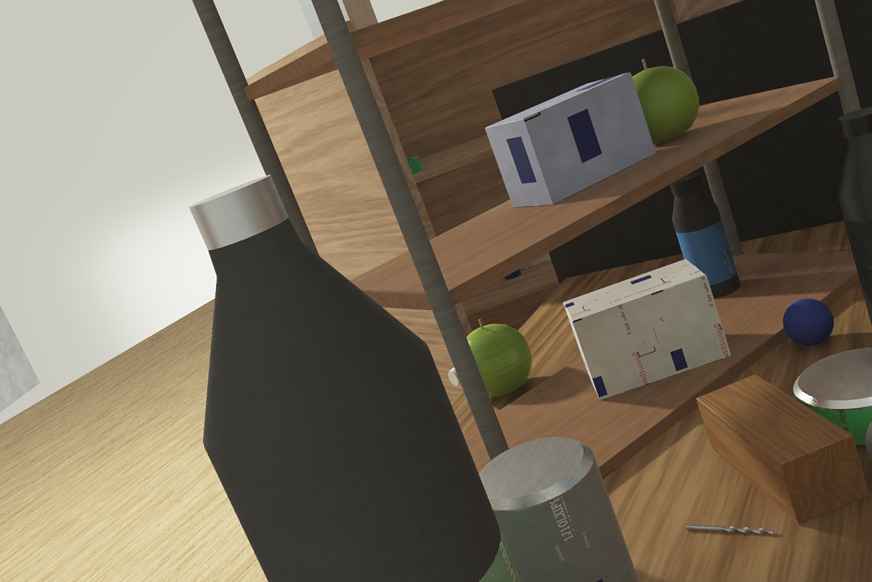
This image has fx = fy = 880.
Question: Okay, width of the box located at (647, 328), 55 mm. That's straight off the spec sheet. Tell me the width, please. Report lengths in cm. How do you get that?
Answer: Actual size ≈ 5.5 cm, as given
So the width is 5.5 cm.
